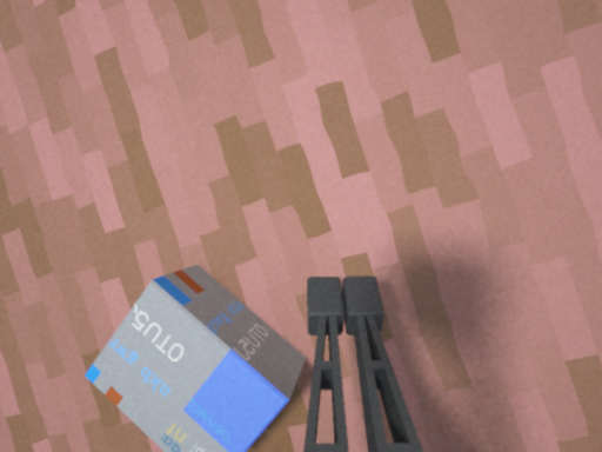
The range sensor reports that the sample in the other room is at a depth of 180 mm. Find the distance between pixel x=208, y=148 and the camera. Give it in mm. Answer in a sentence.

The z-distance from the camera to pixel x=208, y=148 is 143 mm.

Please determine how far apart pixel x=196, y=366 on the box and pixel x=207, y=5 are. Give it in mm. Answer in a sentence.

Going straight from pixel x=196, y=366 on the box to pixel x=207, y=5 covers 142 mm.

